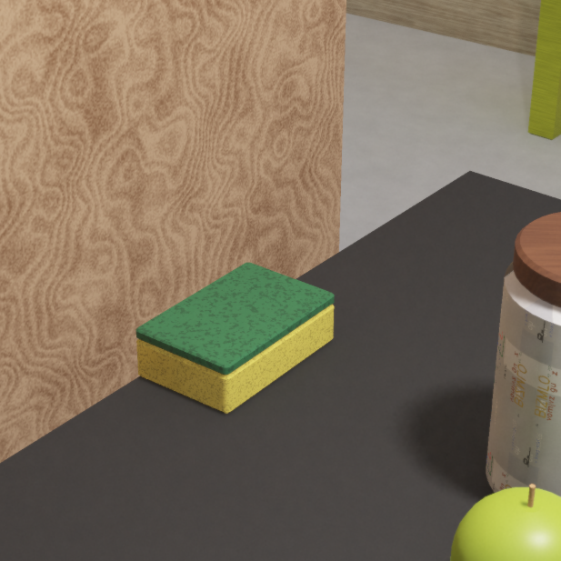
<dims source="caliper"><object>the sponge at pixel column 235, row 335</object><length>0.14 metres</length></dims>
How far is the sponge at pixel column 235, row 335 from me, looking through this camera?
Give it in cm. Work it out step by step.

Physical size ≈ 14.0 cm, as given
Endpoints: (159, 384), (319, 288)
Apparent size = √((319 - 159)² + (384 - 288)²) = 187 px
Focal length ≈ 1470 px
Distance = focal length × physical size / apparent size = 1470 × 14.0 / 187 = 110.1 cm
